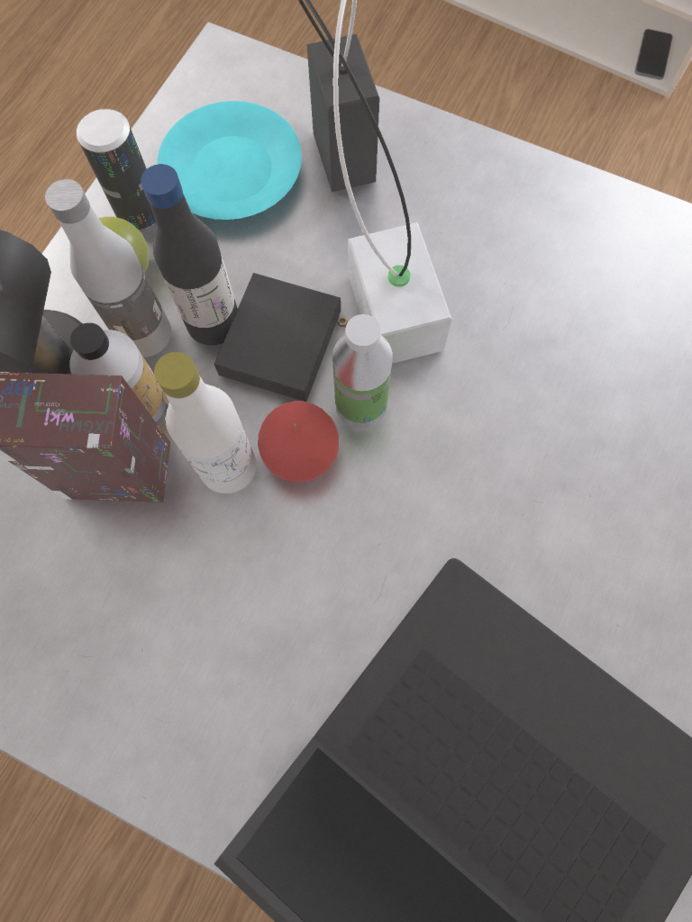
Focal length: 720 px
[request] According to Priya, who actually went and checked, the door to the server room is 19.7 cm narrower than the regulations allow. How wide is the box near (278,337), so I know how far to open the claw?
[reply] Approximately 10.4 cm.
